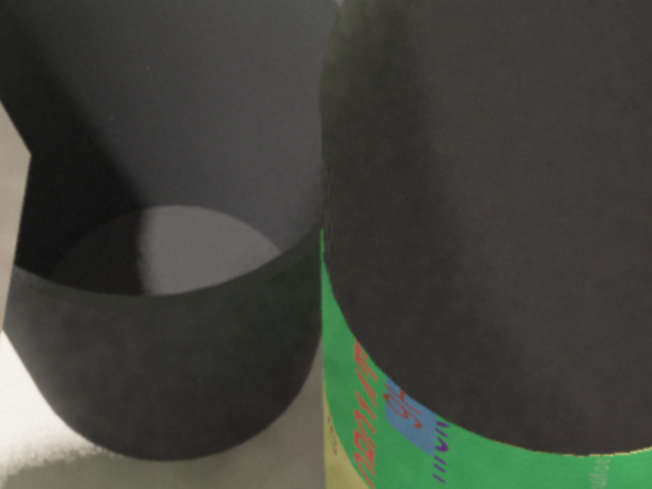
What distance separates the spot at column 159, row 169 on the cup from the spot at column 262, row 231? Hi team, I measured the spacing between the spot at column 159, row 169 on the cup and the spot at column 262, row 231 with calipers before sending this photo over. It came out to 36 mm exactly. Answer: 36 mm
